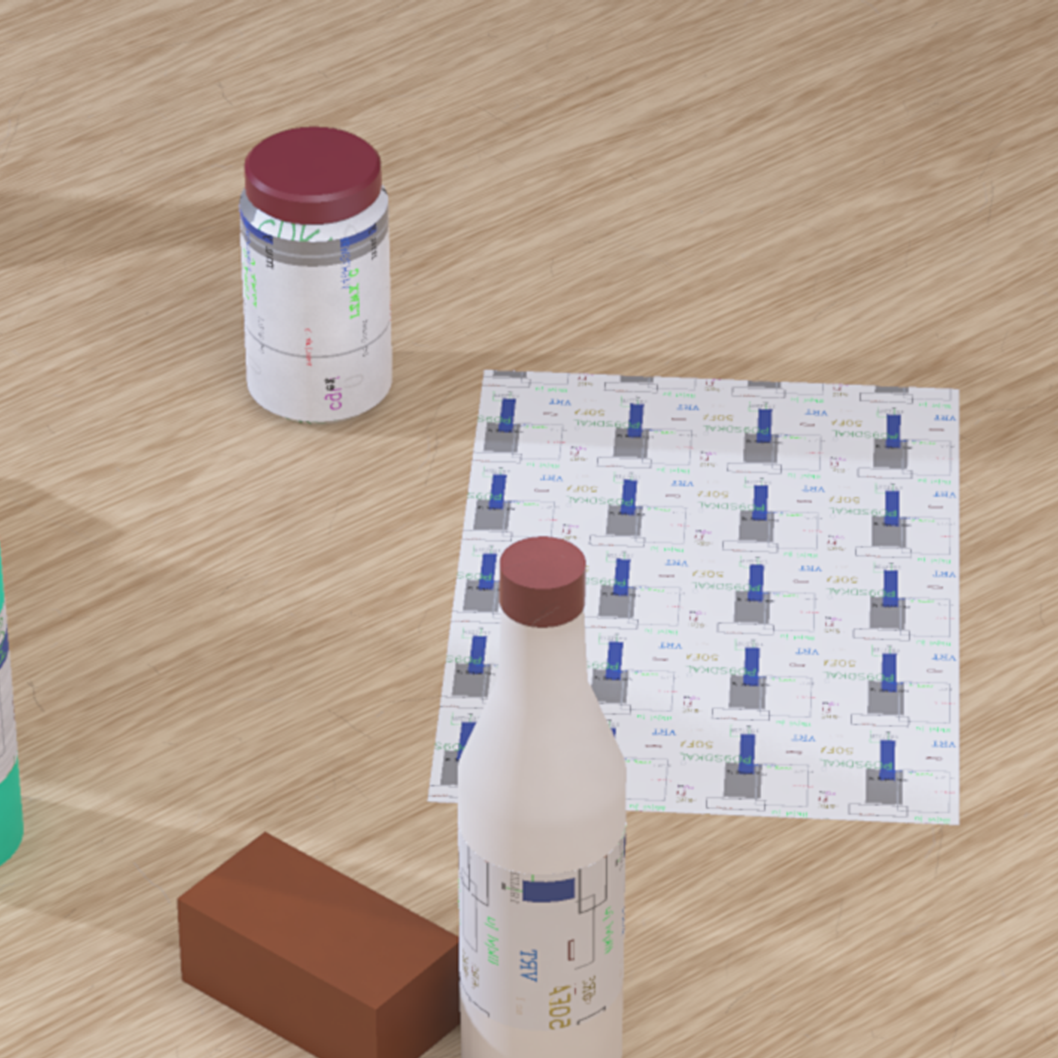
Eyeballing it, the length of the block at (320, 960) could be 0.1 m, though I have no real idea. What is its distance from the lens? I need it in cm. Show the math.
Actual size: about 11.1 cm
Edge pixels: (192, 886), (449, 1032)
Size in pixels = sqrt((449 - 192)^2 + (1032 - 886)^2) = 296 px
Focal length: about 4910 px
Depth = focal length * actual size / size in pixels = 4910 * 11.1 / 296 = 184.1 cm
